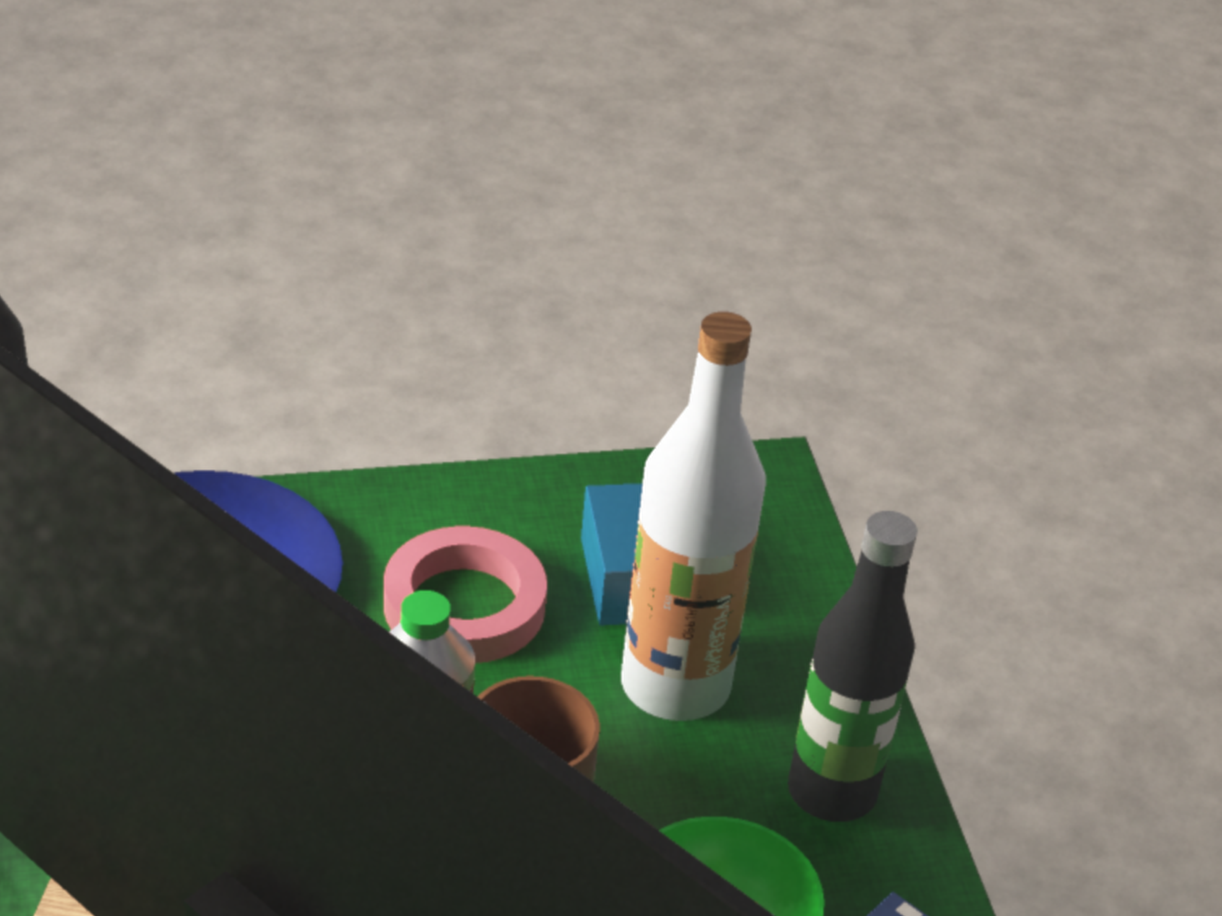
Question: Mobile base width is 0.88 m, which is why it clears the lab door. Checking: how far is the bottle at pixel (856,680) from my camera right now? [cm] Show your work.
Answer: Physical size ≈ 5.8 cm
Edges: (814, 654), (907, 676)
Size in the image = √((907 − 814)² + (676 − 654)²) = 96 px
Focal length ≈ 2180 px
Distance = focal length × physical size / size in the image = 2180 × 5.8 / 96 = 131.7 cm
